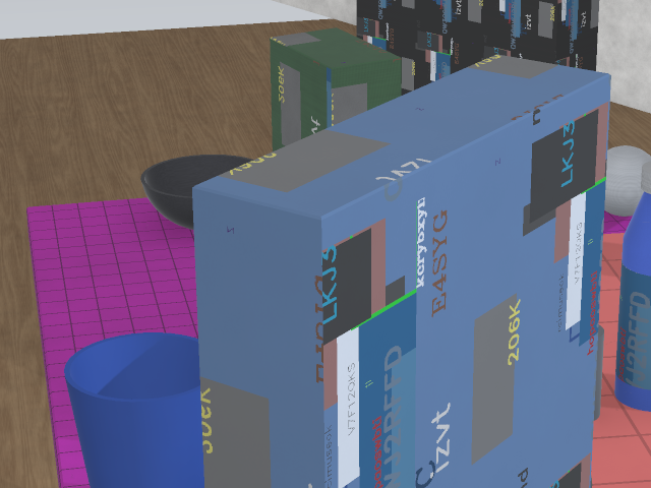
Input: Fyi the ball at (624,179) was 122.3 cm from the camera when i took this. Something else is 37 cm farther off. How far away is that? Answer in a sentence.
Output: Going by the figure you gave, it's 159.3 cm.
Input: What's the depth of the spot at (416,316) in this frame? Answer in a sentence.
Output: The spot at (416,316) is at a depth of 53.4 cm.
